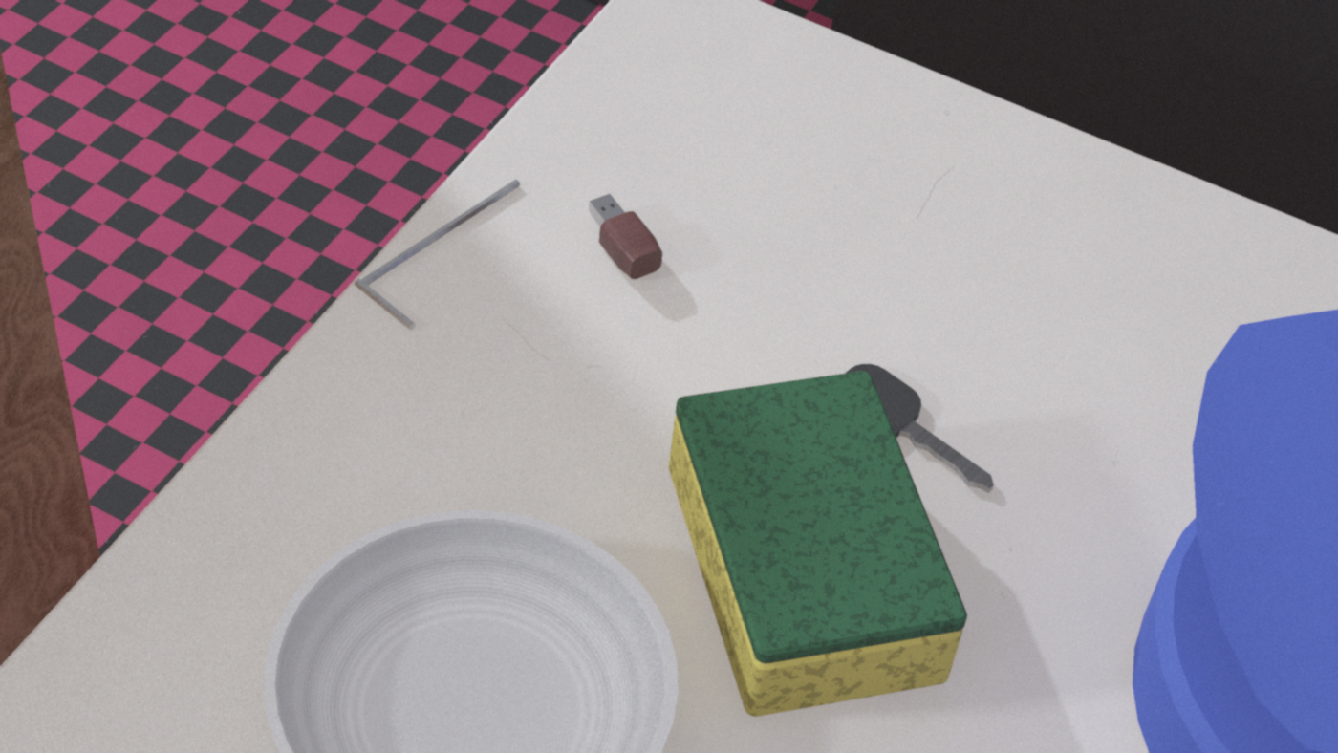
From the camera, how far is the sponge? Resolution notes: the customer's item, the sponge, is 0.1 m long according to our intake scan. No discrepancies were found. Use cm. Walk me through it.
Actual span ≈ 10.0 cm, as given
Edges: (768, 384), (867, 696)
Apparent span = √((867 - 768)² + (696 - 384)²) = 327 px
Focal length ≈ 2220 px
Depth = focal length × actual span / apparent span = 2220 × 10.0 / 327 = 67.9 cm
